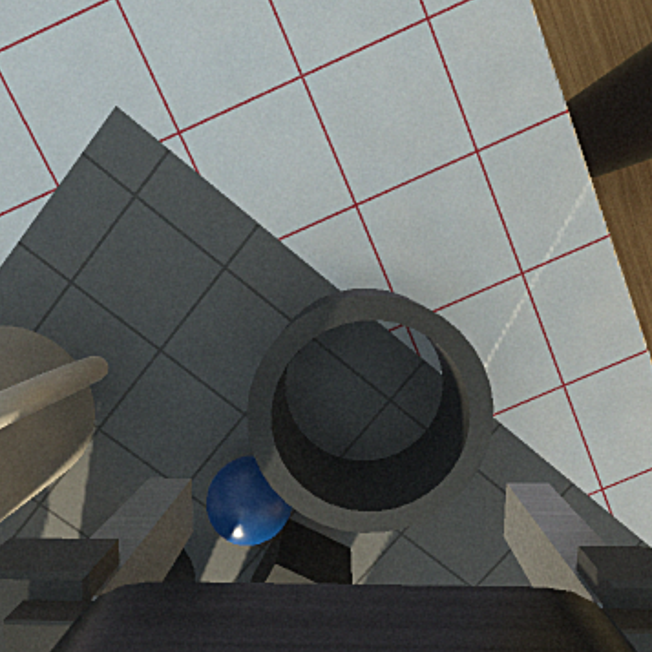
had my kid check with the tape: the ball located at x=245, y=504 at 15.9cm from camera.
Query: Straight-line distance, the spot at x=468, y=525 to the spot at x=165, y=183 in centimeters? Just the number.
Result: 17.9
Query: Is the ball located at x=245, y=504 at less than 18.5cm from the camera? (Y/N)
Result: Y
